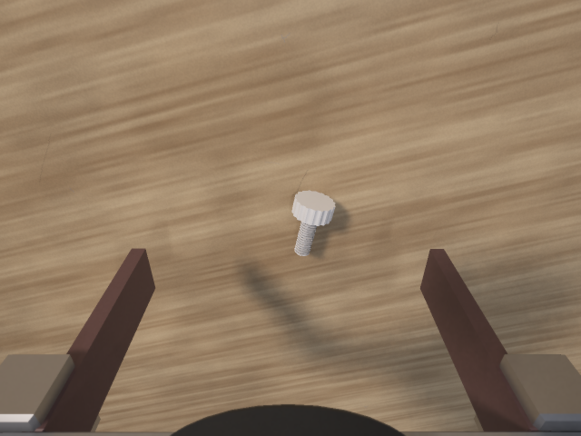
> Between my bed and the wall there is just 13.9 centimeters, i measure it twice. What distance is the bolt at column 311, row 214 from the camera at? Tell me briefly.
Its depth is about 16 centimeters.
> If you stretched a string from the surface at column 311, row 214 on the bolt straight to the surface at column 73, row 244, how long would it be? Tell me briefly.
The distance is about 12.4 centimeters.
